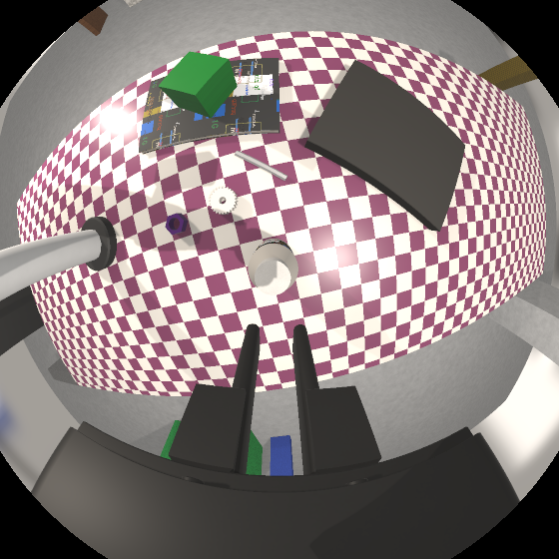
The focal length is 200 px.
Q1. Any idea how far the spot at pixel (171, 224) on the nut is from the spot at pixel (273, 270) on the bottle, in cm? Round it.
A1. 17 centimeters

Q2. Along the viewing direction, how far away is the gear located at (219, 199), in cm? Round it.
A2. 23 centimeters

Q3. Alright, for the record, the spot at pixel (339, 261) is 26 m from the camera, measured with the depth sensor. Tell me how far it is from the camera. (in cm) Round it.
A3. I think there's been a mix-up: it looks like 26 centimeters, not 26 m.

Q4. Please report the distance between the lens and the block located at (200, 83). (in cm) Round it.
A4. 13 centimeters

